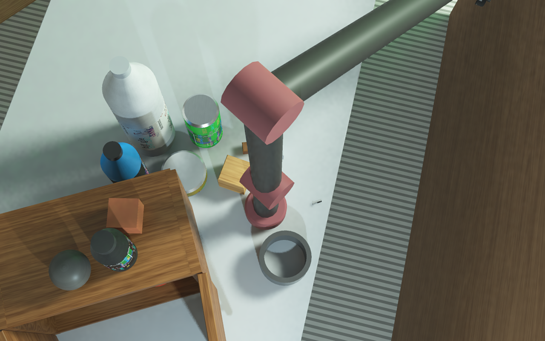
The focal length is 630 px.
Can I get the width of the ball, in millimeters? 55 mm
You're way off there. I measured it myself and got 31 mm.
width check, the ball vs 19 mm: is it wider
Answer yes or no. yes
